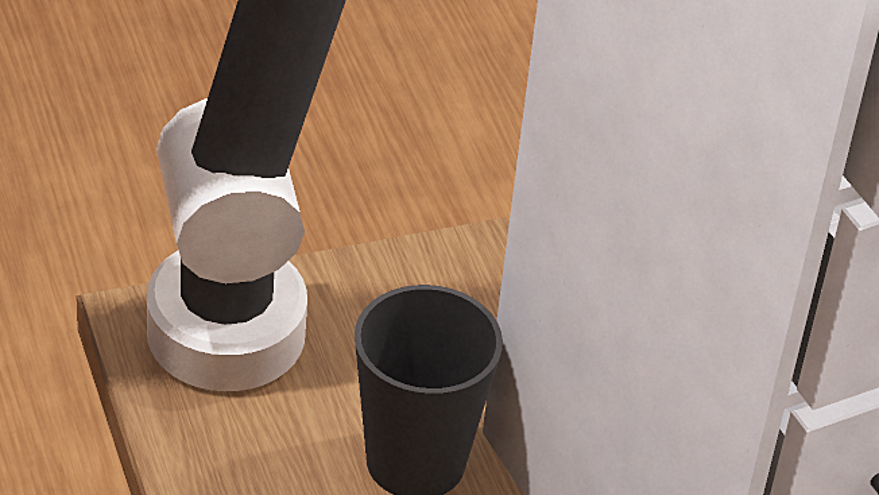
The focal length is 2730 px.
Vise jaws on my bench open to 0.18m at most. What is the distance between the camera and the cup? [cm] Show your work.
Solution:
Actual span ≈ 6.3 cm
Edge pixels: (360, 397), (490, 385)
Apparent span = √((490 - 360)² + (397 - 385)²) = 131 px
Depth = focal length · actual span / apparent span = 2730 · 6.3 / 131 = 131.3 cm
